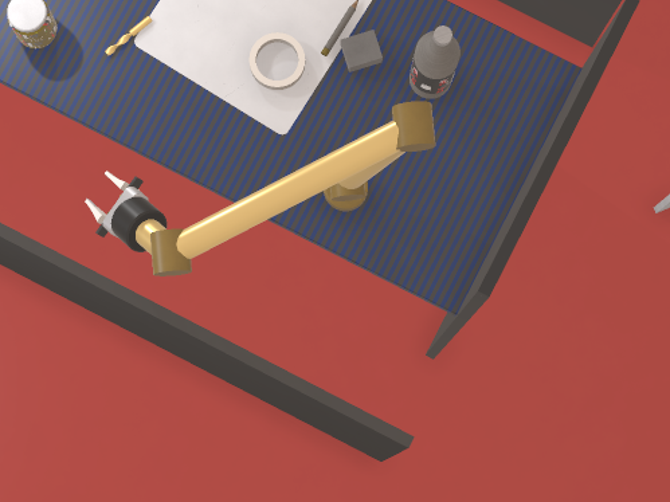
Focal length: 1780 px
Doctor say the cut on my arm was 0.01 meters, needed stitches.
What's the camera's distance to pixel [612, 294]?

around 3.93 meters

